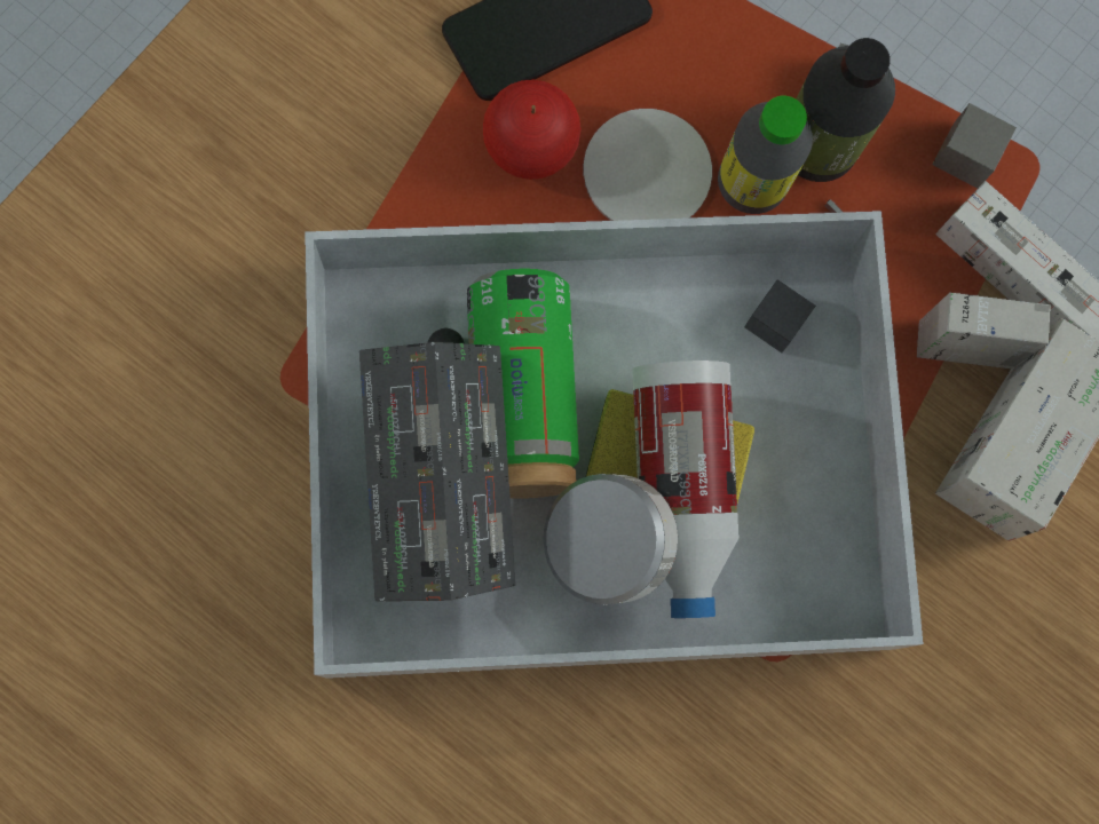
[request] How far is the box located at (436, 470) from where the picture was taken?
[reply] 96.7 cm
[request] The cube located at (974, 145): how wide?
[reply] 4.2 cm
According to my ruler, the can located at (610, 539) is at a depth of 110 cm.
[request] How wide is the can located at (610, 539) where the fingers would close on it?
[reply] 9.6 cm
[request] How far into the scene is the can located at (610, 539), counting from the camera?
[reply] 110 cm
